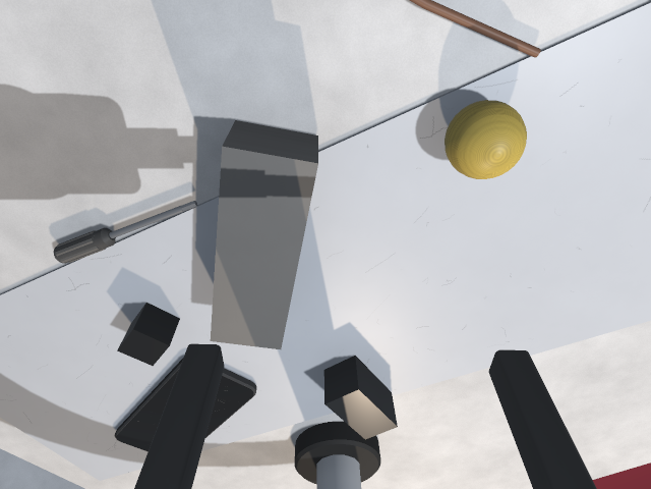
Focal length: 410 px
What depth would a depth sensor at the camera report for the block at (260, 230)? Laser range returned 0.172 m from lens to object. 0.172 m
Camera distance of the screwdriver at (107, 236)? 0.201 m
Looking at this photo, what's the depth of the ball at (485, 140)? 0.153 m
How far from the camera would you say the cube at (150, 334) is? 0.22 m
